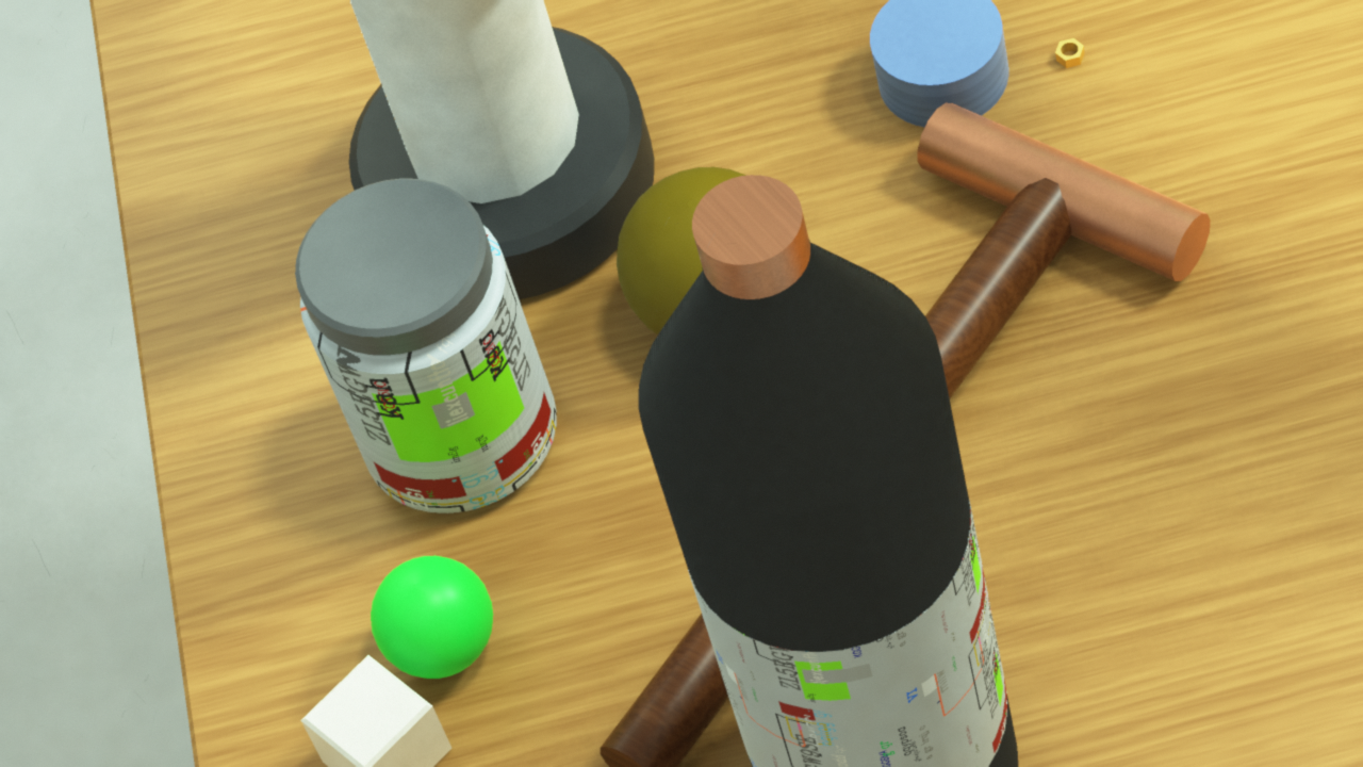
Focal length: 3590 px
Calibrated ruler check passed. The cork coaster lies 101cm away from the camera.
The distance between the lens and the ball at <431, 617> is 123.5cm.
